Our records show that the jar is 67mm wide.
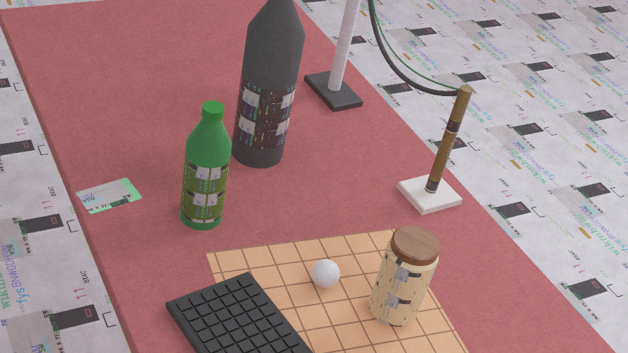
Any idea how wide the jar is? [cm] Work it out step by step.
Real size = 6.7 cm (given)
No estimate is needed, so the answer is 6.7 cm.
